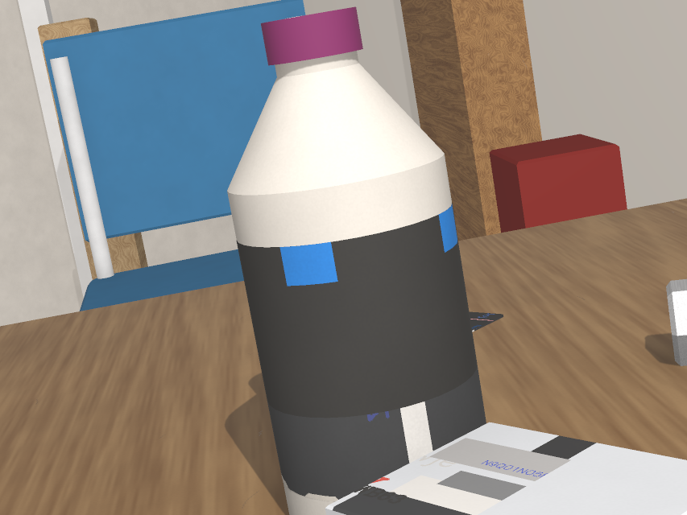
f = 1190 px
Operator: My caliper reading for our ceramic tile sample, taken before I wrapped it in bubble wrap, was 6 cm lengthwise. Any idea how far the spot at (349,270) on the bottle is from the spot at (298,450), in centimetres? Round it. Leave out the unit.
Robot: 6
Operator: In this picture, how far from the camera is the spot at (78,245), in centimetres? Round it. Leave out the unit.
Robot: 315
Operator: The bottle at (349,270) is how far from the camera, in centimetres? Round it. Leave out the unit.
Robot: 35
